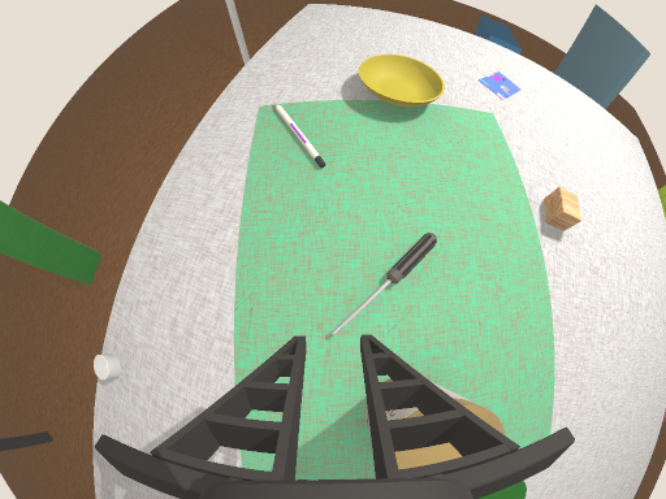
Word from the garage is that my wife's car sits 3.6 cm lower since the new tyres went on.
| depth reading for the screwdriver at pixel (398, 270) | 21.5 cm. |
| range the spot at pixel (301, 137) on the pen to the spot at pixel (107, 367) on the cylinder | 32.9 cm. |
